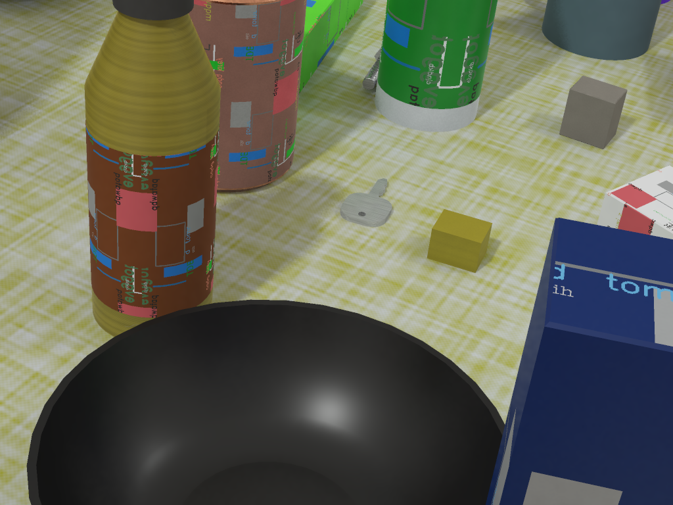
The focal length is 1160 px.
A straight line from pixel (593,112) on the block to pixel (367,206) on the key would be 15.9 centimeters long.
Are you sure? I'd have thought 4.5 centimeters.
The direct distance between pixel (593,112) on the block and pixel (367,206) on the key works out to 15.9 centimeters.
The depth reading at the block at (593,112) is 66.4 centimeters.
